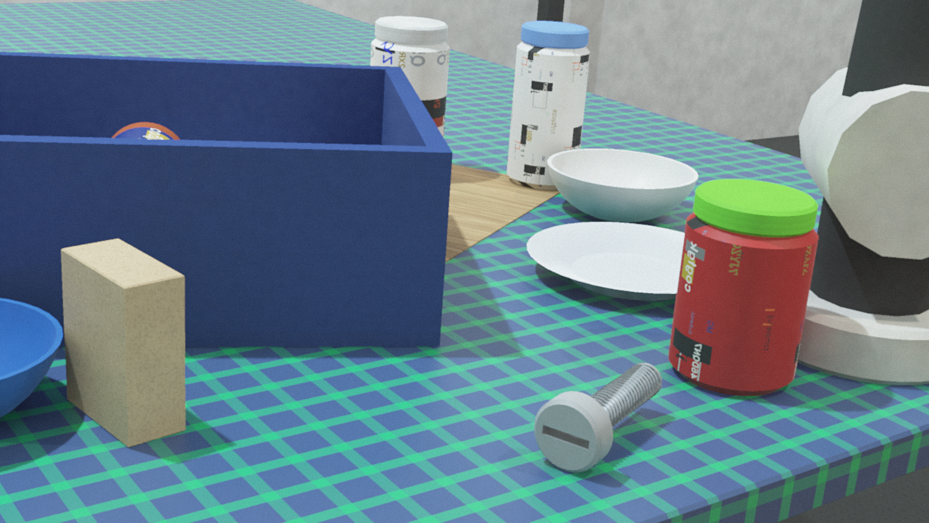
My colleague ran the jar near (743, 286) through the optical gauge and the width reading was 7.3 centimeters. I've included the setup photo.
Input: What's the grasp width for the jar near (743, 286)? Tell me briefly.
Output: 7.3 centimeters wide.
